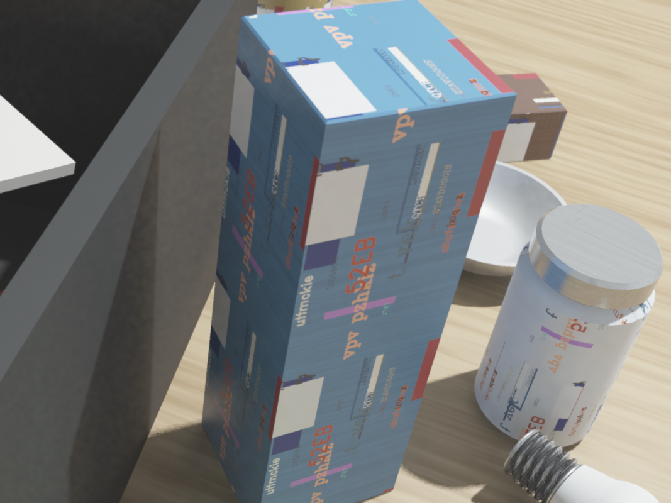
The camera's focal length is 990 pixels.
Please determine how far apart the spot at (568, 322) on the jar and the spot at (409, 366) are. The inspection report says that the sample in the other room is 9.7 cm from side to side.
7.9 cm
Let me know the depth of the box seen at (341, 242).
31.7 cm
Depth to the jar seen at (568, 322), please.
41.7 cm
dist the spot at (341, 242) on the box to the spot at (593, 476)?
17.8 cm
